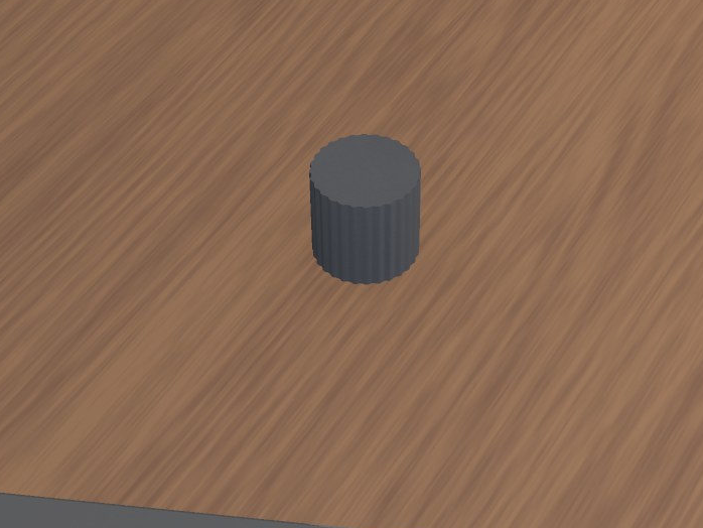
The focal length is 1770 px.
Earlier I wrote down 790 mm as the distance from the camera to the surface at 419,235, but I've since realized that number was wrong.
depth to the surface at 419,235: 432 mm
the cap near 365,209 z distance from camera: 408 mm
